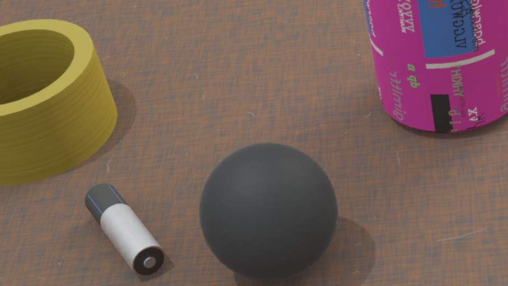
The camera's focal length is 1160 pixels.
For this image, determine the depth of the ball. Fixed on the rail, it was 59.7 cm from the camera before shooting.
59.7 cm
